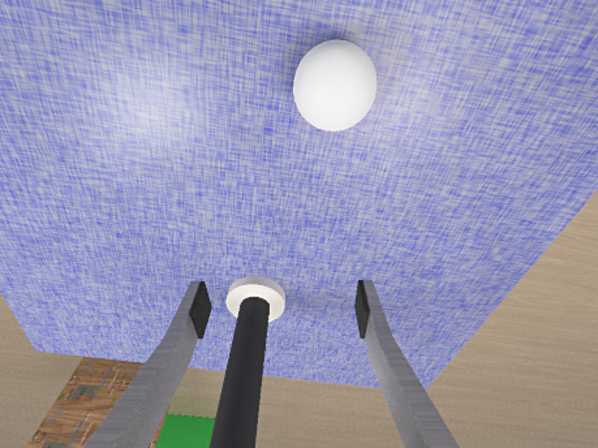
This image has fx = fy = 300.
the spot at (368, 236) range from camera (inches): 15.8
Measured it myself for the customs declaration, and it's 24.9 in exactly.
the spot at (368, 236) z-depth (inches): 24.9
